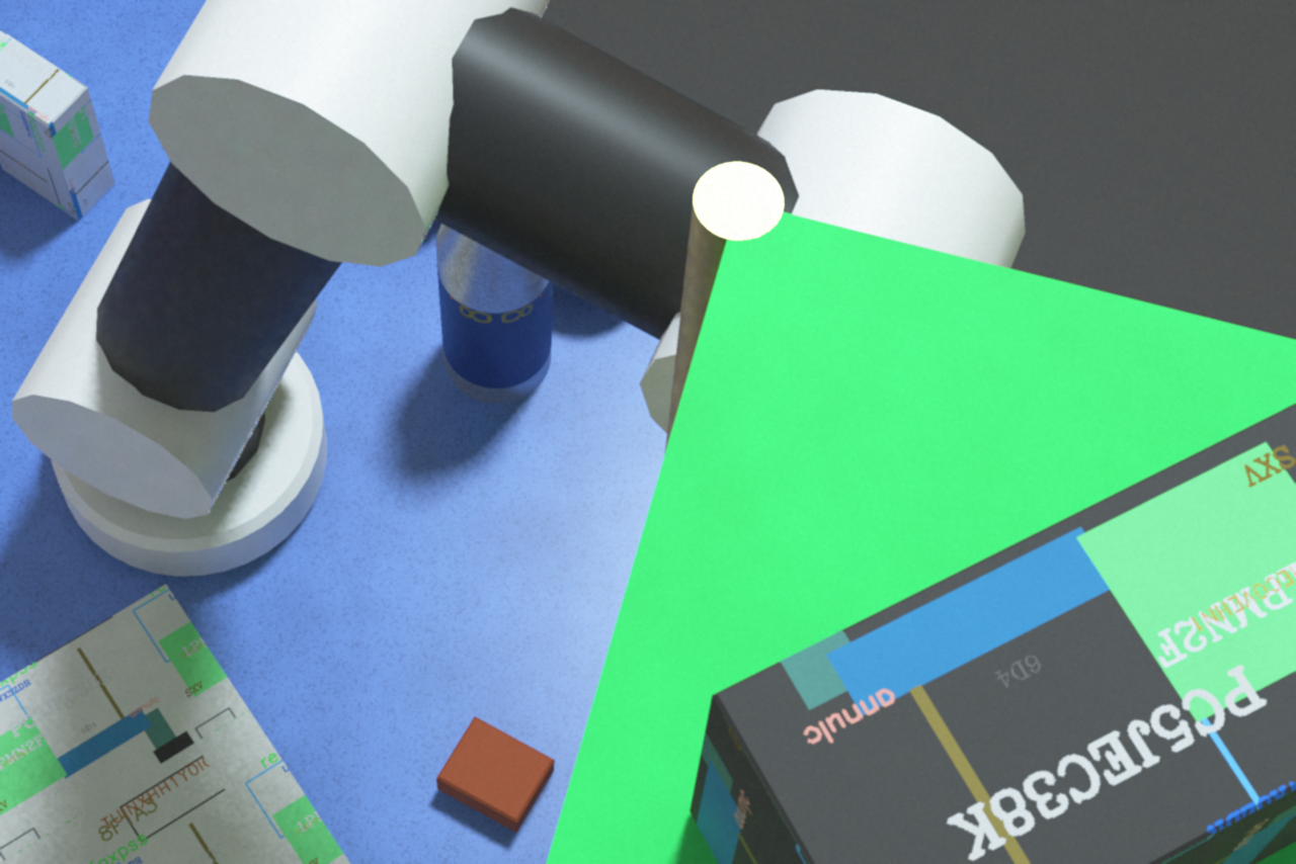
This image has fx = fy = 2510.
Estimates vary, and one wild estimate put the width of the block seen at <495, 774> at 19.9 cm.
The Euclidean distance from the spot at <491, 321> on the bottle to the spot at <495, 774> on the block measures 18.9 cm.
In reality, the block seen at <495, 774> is 4 cm wide.
